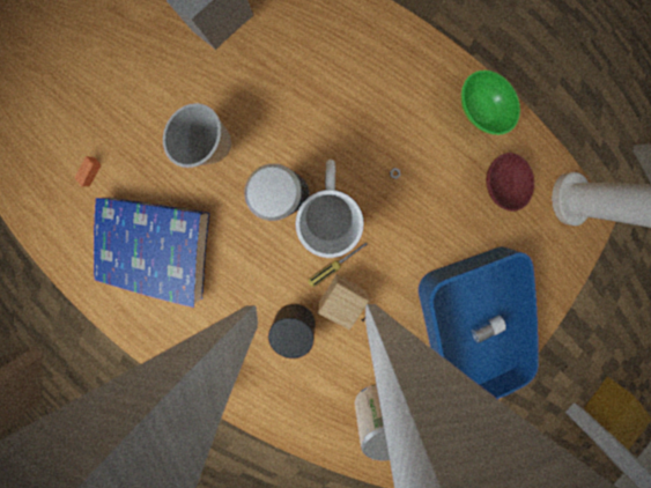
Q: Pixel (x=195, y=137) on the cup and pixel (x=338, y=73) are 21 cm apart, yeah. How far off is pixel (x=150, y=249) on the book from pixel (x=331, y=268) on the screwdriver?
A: Approx. 25 cm.
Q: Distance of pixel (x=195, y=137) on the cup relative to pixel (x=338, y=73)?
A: 21 cm.
